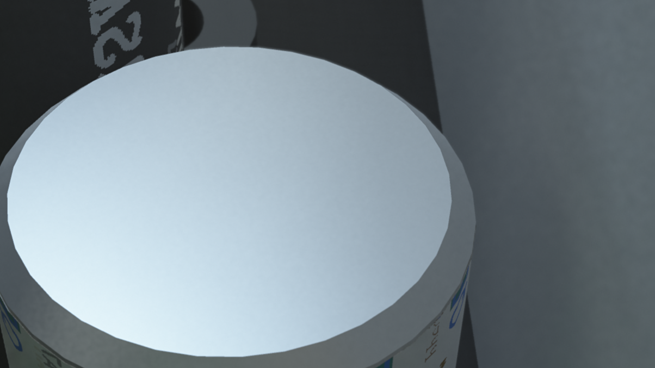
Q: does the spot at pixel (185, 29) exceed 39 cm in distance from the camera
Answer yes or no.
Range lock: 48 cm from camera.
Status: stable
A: Yes
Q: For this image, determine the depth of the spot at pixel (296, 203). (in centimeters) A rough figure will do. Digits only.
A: 24
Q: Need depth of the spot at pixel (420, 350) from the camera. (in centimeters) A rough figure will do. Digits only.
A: 23
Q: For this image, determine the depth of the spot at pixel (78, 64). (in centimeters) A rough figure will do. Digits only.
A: 29
